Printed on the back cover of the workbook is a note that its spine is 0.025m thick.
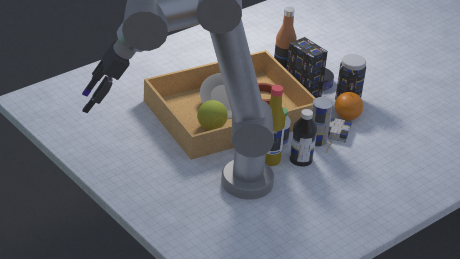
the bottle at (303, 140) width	0.06m
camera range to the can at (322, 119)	2.81m
